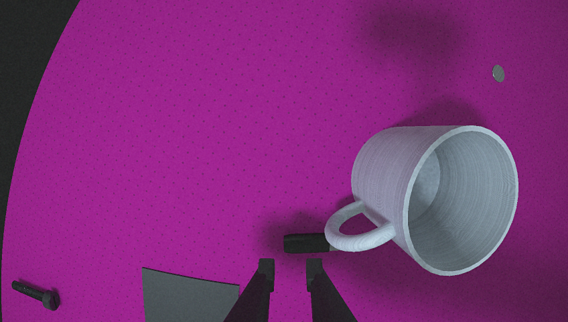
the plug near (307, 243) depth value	23 cm
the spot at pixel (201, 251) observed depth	23.7 cm
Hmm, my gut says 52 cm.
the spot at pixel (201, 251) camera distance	23.7 cm
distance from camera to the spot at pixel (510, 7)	22.7 cm
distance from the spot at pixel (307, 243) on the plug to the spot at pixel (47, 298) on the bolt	28.8 cm
